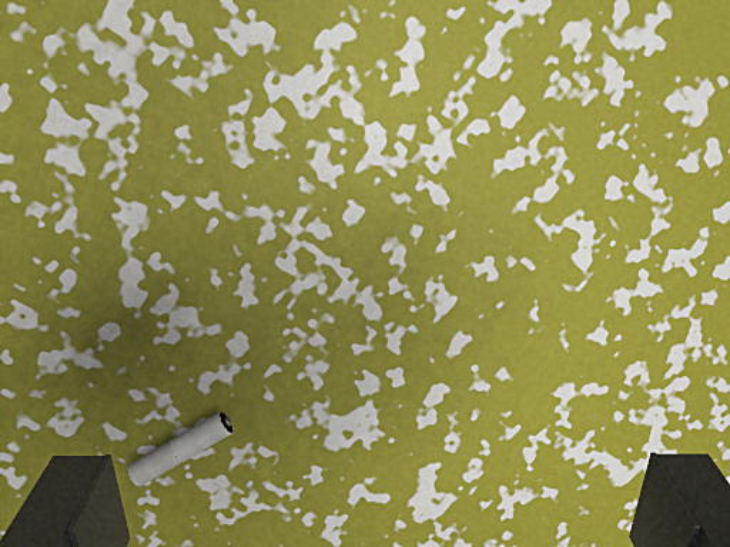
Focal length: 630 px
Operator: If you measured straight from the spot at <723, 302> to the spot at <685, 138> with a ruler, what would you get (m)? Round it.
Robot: About 0.08 metres.
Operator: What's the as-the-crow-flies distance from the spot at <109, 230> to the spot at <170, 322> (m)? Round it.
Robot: About 0.04 metres.
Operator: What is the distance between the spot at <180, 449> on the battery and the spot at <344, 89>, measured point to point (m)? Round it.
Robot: About 0.16 metres.
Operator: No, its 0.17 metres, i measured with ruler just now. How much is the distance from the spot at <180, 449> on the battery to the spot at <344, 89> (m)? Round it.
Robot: 0.17 metres.
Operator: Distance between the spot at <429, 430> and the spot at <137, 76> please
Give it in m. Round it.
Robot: About 0.2 metres.
